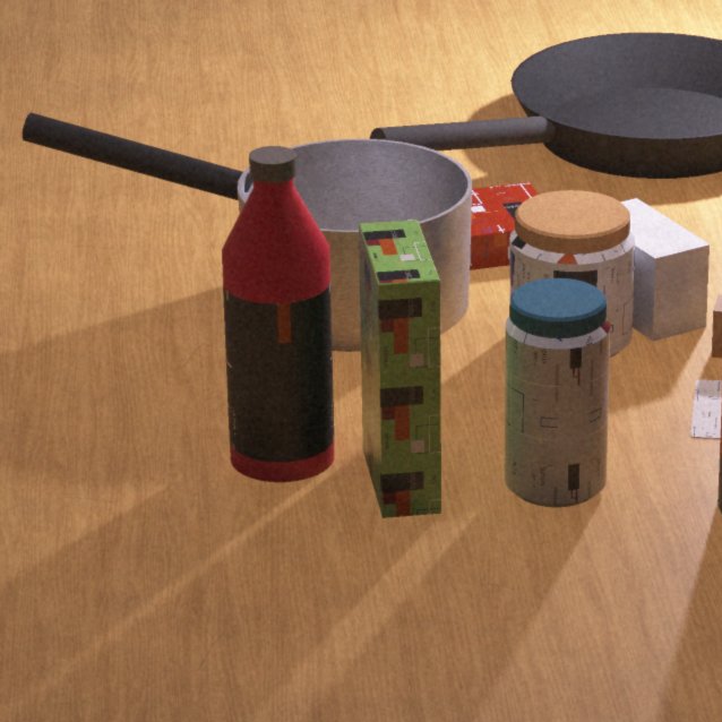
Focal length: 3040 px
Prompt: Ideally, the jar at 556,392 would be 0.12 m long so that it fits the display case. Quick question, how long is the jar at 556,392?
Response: ~0.15 m

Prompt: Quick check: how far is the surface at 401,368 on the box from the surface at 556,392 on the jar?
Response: ~0.1 m

